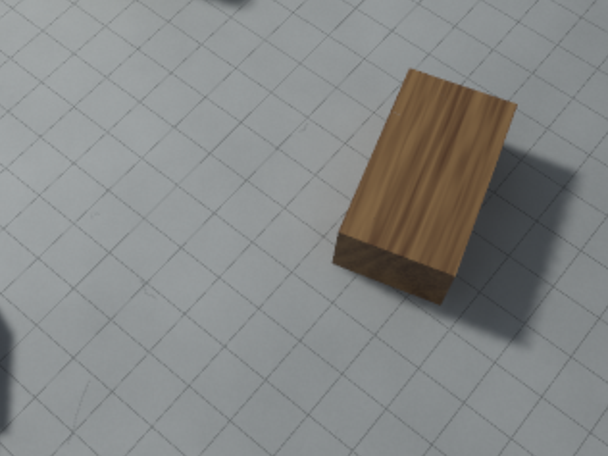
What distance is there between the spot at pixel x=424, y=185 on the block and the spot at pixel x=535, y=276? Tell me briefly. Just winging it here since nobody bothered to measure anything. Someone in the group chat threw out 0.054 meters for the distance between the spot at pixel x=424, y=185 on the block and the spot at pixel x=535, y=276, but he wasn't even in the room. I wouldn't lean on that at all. ~0.04 meters
